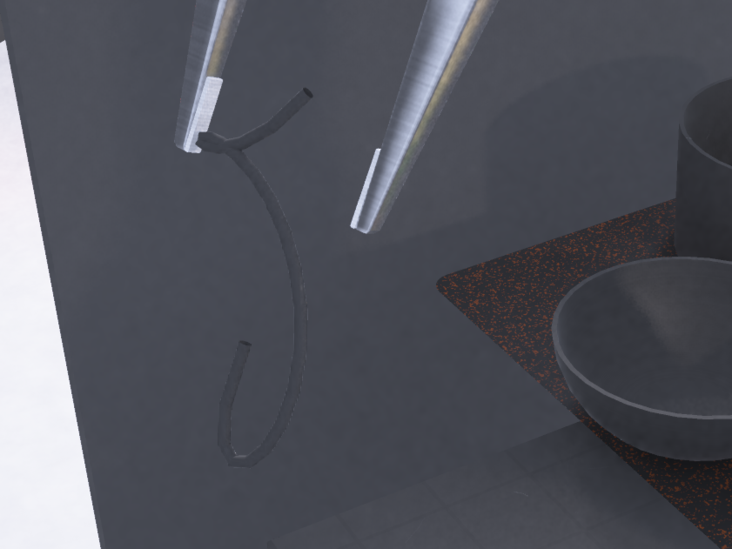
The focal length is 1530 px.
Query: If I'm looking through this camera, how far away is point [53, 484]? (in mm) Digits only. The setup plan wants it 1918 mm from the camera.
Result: 2332
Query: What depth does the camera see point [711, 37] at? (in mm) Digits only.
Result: 1300
